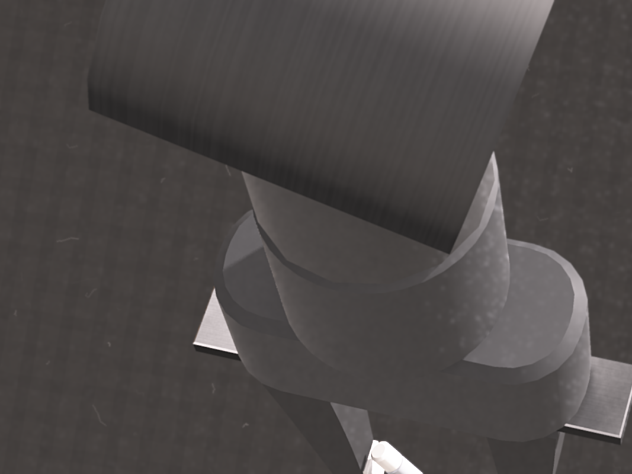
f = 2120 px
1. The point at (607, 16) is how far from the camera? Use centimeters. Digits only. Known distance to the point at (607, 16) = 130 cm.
130
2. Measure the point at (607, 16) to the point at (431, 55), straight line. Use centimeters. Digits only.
95.8
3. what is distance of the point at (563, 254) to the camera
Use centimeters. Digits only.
128.4
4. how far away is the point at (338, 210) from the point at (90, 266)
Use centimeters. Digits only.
88.9
